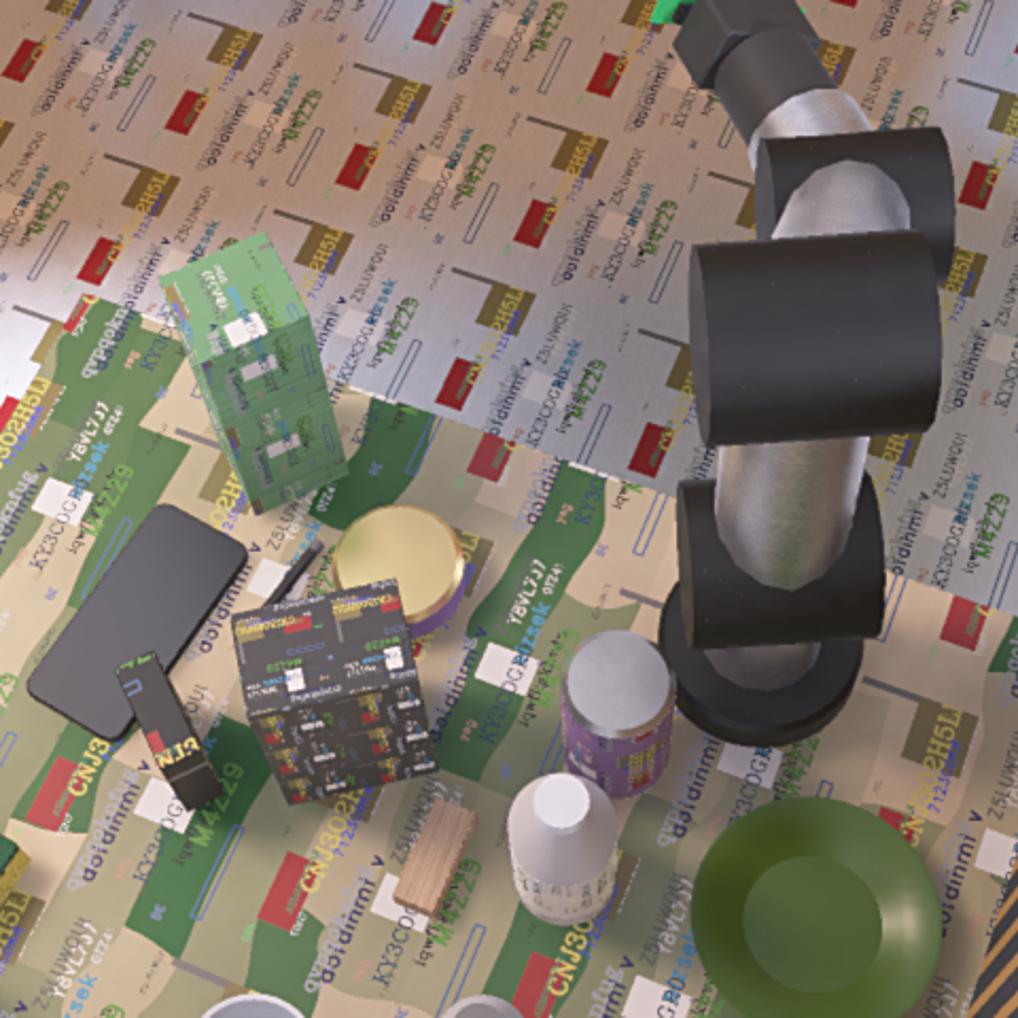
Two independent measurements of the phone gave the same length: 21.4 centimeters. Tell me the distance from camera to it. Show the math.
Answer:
Real span = 21.4 cm (your figure)
Edge pixels: (68, 720), (206, 524)
Span in pixels = √((206 - 68)² + (720 - 524)²) = 240 px
Focal length ≈ 1930 px
Depth = focal length · real span / span in pixels = 1930 · 21.4 / 240 = 172.1 cm
